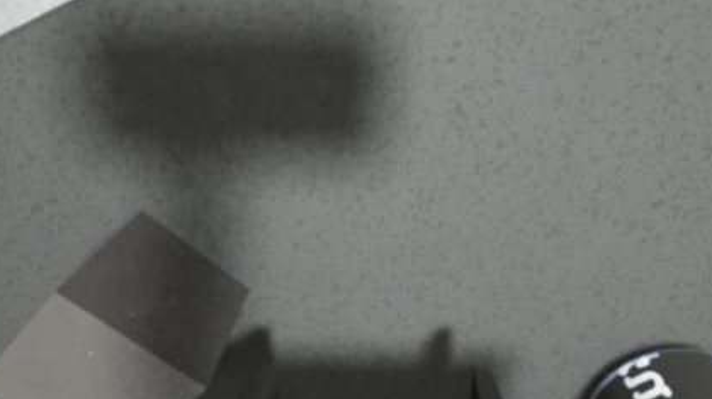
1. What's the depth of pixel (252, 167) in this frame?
It's 138 millimetres away.
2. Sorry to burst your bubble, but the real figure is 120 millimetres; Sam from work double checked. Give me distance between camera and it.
The camera is 120 millimetres from pixel (252, 167).
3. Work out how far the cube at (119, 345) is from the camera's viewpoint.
100 millimetres from the camera.
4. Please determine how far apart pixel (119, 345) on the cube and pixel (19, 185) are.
Straight line: 56 millimetres.
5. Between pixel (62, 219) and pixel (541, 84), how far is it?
Straight line: 125 millimetres.
